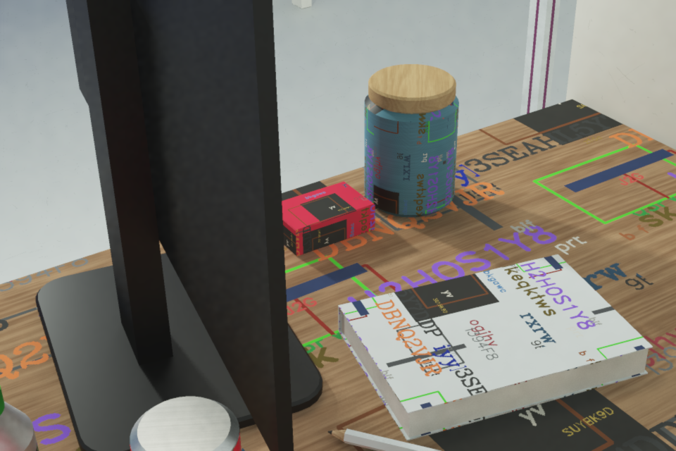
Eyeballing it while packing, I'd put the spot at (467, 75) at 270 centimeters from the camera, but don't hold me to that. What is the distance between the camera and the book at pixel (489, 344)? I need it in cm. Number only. 73.3
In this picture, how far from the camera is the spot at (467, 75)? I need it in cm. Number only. 329.7
